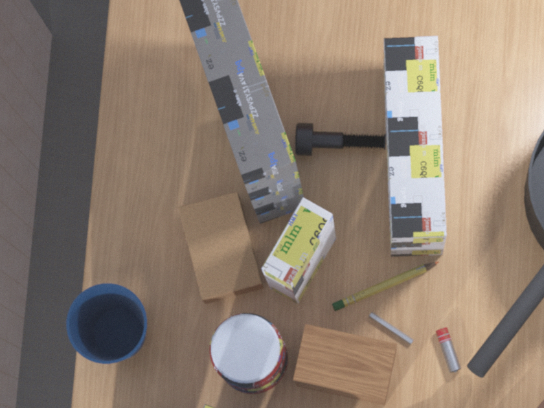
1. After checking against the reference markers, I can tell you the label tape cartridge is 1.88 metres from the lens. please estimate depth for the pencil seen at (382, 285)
2.32 metres.
